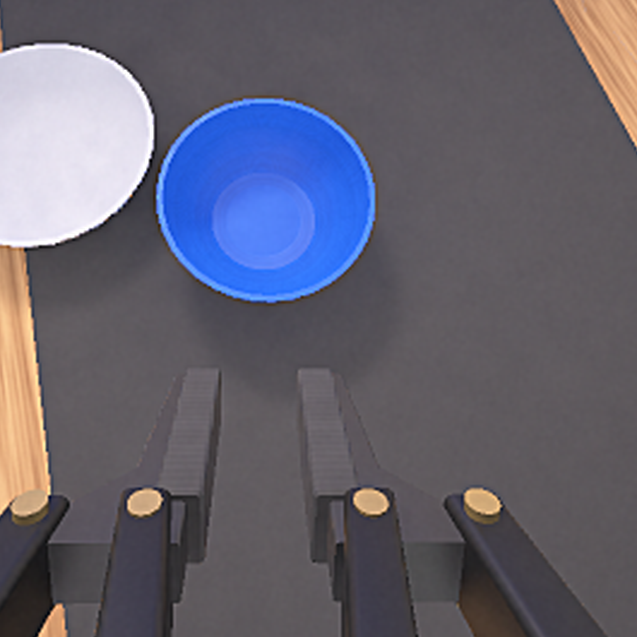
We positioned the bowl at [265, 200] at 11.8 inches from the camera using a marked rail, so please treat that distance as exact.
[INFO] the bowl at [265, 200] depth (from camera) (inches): 11.8
